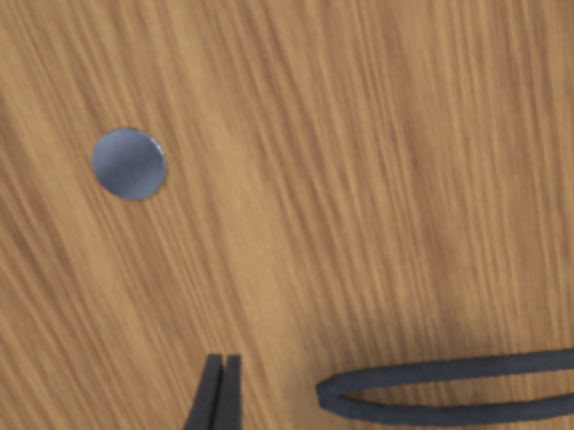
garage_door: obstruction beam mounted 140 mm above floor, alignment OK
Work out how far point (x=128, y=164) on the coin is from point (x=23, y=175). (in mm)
approximately 30 millimeters
